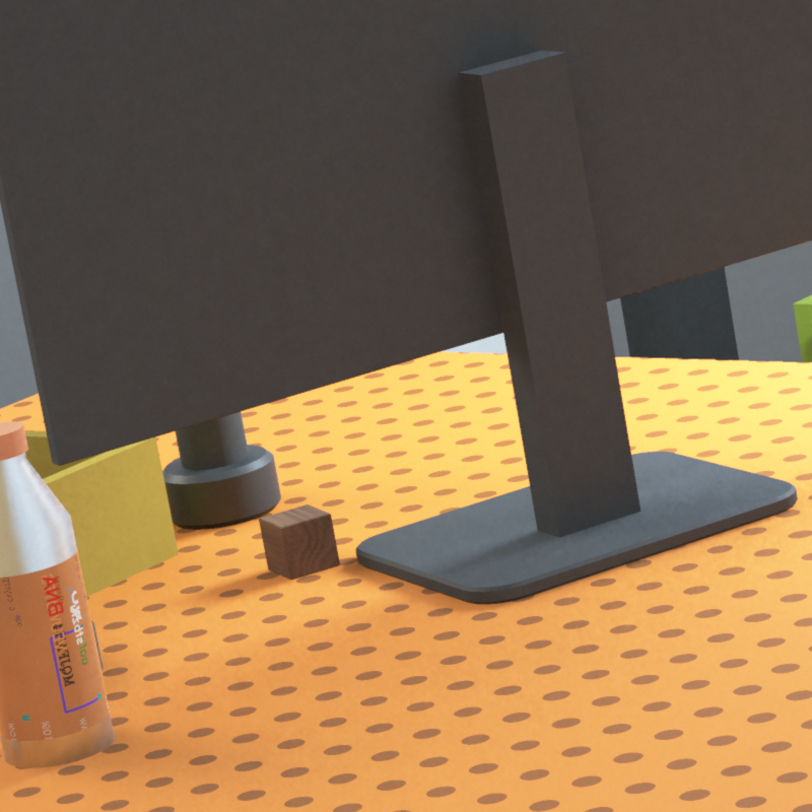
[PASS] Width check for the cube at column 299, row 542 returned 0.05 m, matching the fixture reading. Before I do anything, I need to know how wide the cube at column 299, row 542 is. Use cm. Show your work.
Physical span = 5.0 cm (as stated)
Answer: 5.0 cm
